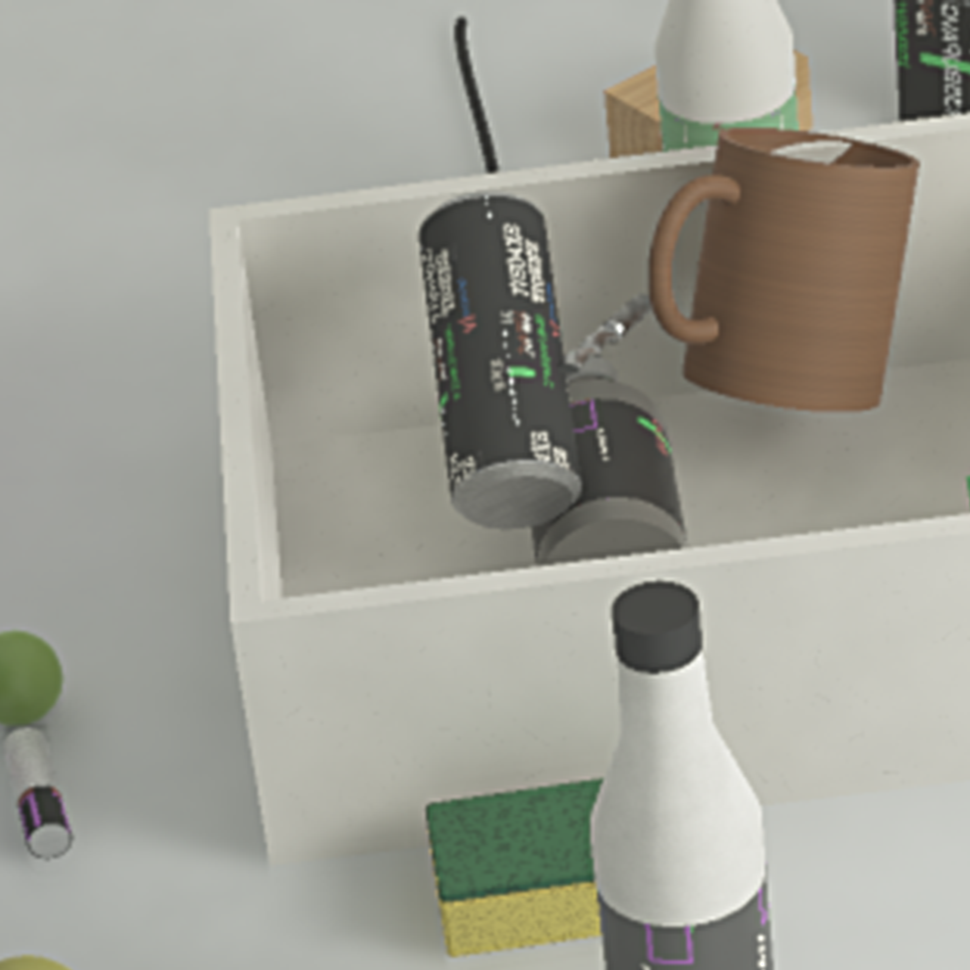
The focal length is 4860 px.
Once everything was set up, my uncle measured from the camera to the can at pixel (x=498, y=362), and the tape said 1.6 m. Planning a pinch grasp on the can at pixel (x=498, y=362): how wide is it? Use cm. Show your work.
Distance from the camera ≈ 160.0 cm (as stated)
Opposite edges: (436, 368), (559, 351)
Apparent span = sqrt((559 - 436)^2 + (368 - 351)^2) = 124 px
Physical span = distance from the camera * apparent span / focal length = 160.0 * 124 / 4860 = 4.1 cm
